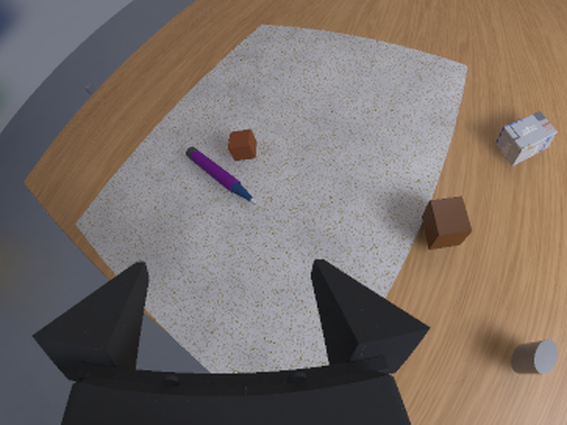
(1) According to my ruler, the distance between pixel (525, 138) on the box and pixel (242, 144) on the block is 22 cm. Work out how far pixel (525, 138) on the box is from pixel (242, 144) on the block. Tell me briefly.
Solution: 22 cm
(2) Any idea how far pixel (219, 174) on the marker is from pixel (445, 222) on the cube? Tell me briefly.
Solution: Straight line: 15.8 cm.
